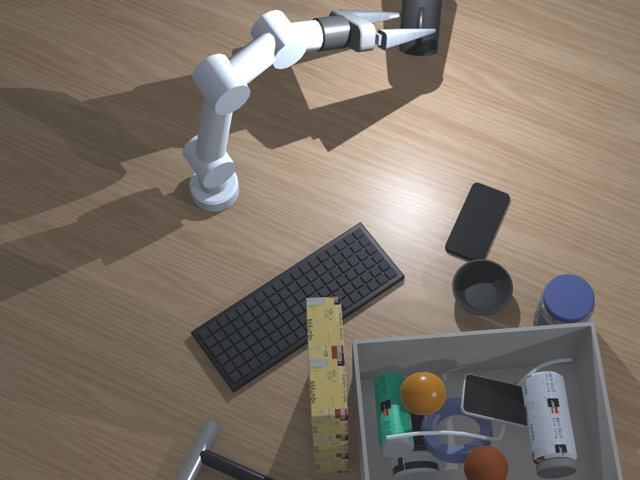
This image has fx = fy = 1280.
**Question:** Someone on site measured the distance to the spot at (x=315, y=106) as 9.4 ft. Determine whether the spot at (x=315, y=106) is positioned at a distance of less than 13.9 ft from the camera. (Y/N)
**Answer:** Y

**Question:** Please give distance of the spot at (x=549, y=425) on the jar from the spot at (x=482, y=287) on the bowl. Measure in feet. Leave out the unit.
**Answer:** 1.4

